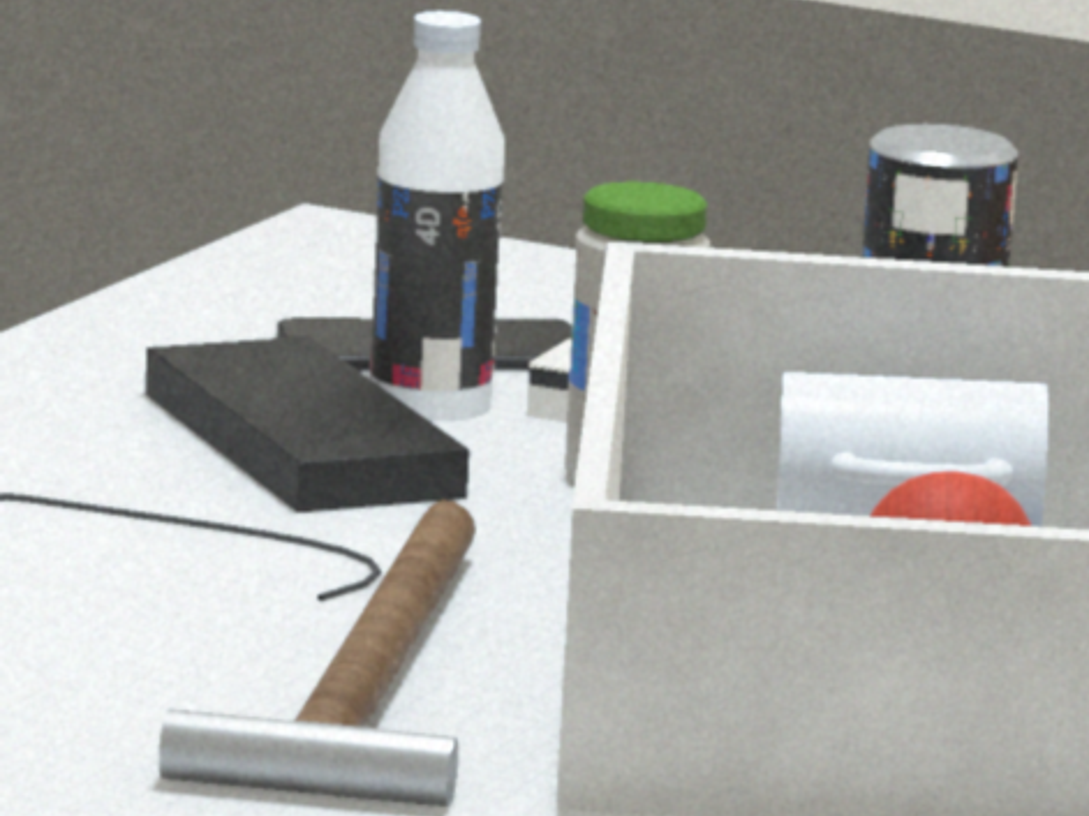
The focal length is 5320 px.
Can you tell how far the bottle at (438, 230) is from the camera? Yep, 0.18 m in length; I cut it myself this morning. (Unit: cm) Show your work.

True span ~ 18.0 cm, as given
Edges: (429, 419), (447, 13)
Apparent span = sqrt((447 - 429)**2 + (419 - 13)**2) = 406 px
Distance from the camera = focal length * true span / apparent span = 5320 * 18.0 / 406 = 235.9 cm
